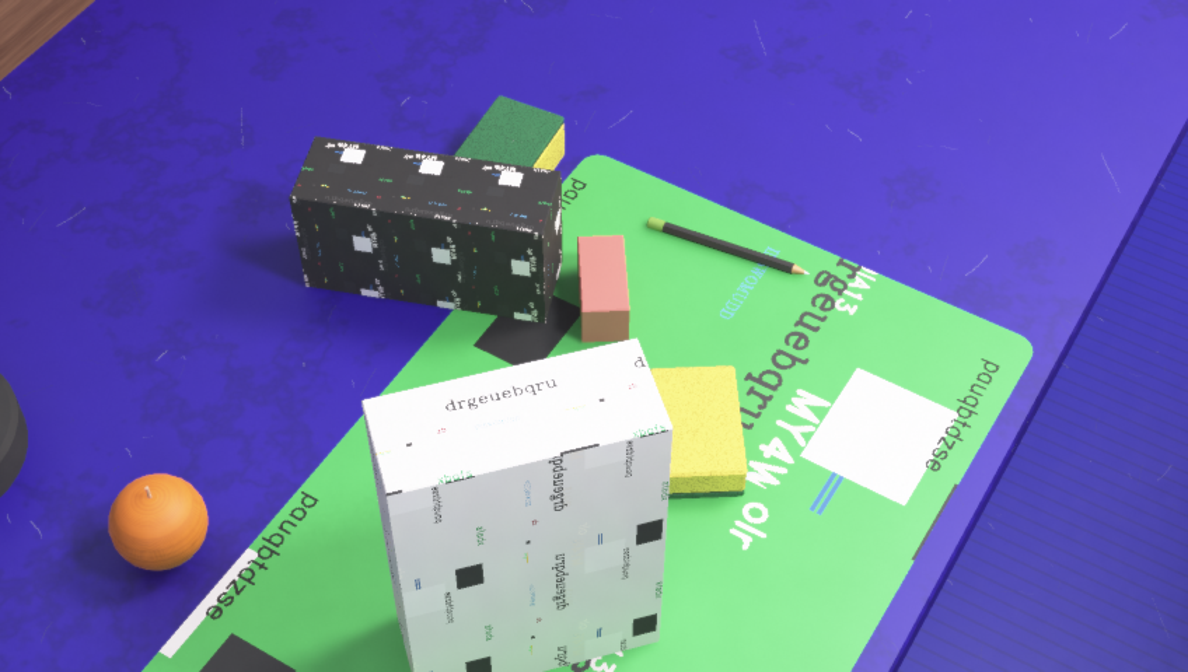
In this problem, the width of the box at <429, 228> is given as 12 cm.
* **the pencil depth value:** 140.7 cm
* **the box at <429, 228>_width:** 12 cm
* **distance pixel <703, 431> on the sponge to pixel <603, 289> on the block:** 14.8 cm
